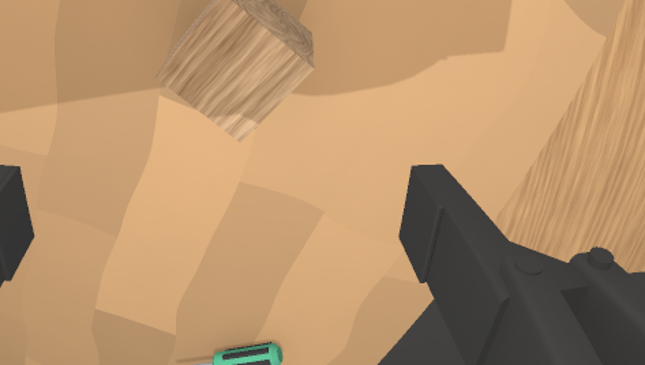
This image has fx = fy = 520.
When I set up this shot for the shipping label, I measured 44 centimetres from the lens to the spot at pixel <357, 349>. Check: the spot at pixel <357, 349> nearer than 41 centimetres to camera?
no
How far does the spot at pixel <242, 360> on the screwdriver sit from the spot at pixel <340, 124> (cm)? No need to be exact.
approx. 23 centimetres
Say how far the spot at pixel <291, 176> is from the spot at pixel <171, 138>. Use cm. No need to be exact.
approx. 8 centimetres
